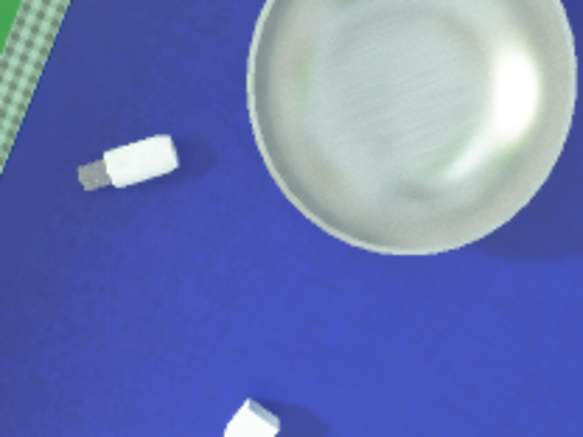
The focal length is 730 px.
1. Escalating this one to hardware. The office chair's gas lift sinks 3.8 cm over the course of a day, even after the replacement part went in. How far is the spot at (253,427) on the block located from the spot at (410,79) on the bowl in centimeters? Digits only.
19.6
